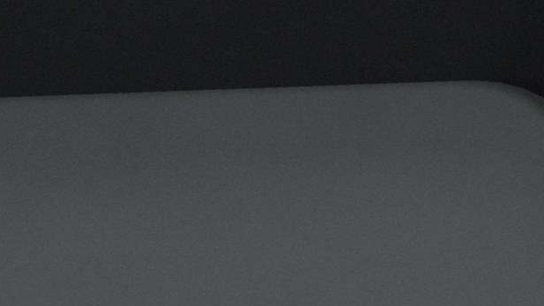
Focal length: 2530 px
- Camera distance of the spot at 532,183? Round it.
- 0.48 m
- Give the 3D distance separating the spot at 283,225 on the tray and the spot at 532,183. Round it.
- 0.05 m
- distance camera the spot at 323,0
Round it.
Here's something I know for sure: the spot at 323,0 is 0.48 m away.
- 0.48 m
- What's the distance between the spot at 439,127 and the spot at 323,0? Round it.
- 0.03 m
